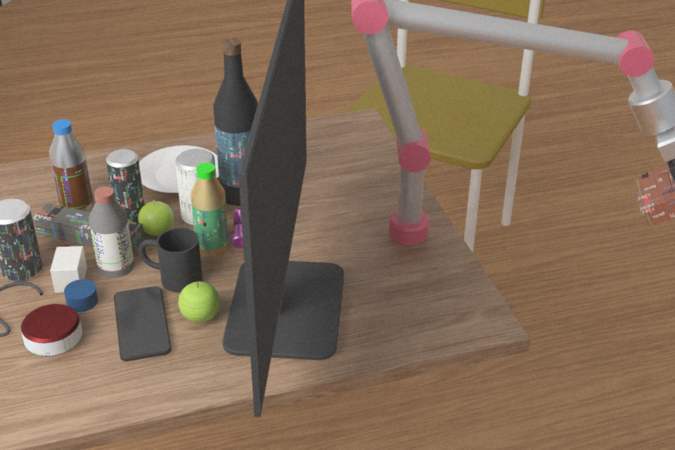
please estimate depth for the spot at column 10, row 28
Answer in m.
4.2m.

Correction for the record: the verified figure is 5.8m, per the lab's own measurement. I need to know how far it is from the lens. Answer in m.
5.8m.

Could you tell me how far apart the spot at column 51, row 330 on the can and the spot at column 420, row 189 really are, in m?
0.9m.

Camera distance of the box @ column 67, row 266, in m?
2.1m.

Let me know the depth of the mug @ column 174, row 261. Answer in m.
2.1m.

